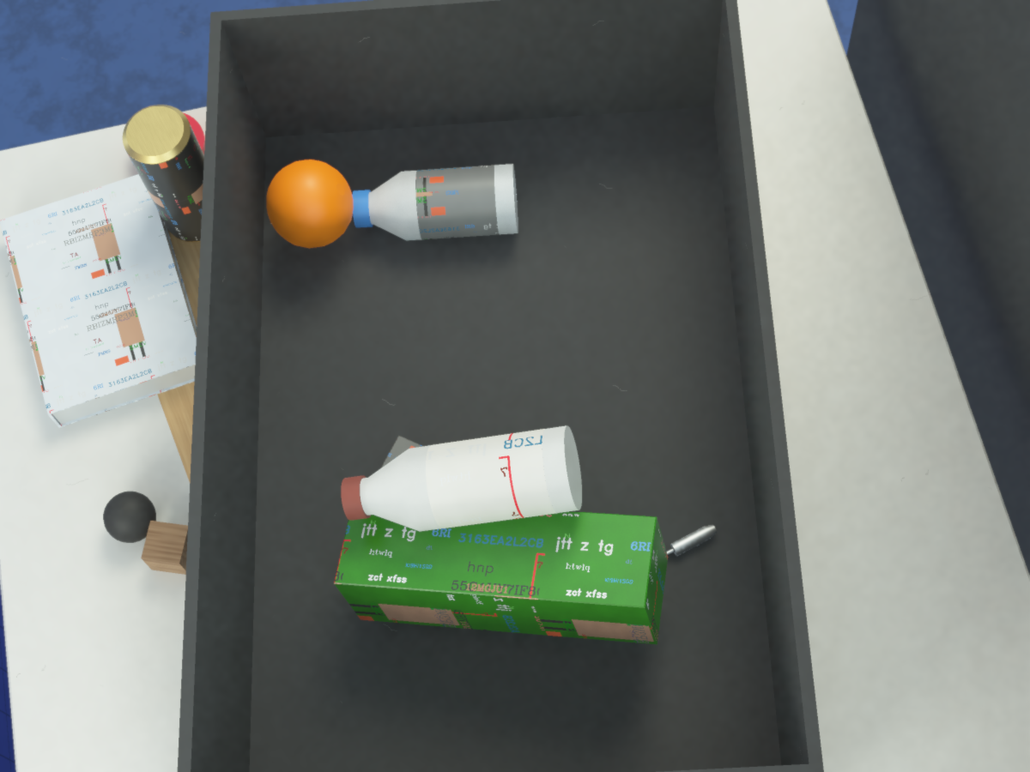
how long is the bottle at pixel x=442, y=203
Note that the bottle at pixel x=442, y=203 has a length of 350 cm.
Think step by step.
350 cm can't be right, so I'll go by the picture.
Distance from the camera ≈ 131.0 cm
Edge pixels: (352, 209), (516, 198)
Span in pixels = √((516 - 352)² + (209 - 198)²) = 164 px
Focal length ≈ 1630 px
True span = distance from the camera × span in pixels / focal length = 131.0 × 164 / 1630 = 13.2 cm
